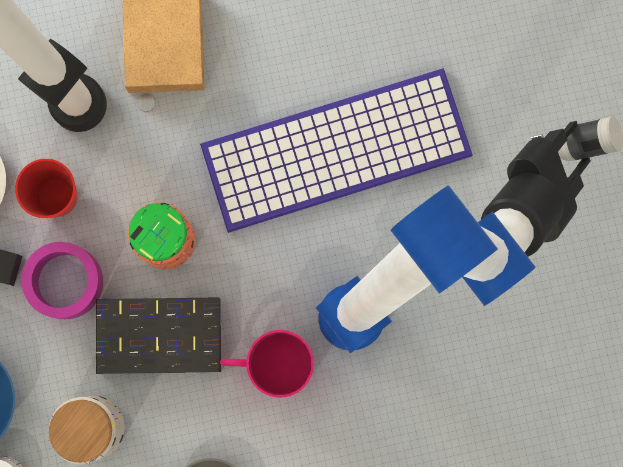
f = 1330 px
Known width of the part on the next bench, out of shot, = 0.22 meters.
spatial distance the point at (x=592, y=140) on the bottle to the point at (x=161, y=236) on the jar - 0.56 meters
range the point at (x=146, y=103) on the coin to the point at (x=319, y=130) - 0.25 meters
